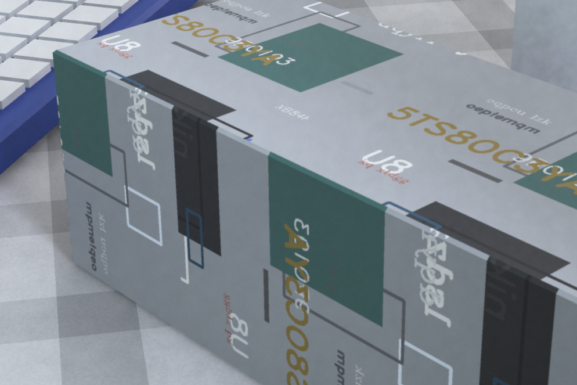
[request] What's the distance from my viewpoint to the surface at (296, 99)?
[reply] 336 millimetres.
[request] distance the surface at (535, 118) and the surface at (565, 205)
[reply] 44 millimetres.
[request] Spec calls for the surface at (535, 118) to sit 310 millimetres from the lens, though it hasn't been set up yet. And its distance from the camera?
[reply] 324 millimetres.
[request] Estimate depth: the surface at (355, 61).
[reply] 356 millimetres.
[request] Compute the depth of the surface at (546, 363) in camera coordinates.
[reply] 264 millimetres.
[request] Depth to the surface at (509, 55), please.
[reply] 533 millimetres.
